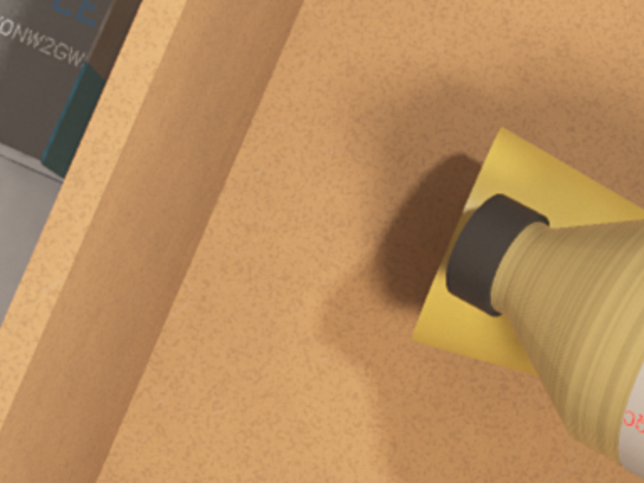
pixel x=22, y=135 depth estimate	71 centimetres
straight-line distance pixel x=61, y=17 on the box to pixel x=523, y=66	15 centimetres
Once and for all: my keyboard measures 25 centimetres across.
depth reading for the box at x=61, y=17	71 centimetres
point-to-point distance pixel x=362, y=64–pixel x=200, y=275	8 centimetres
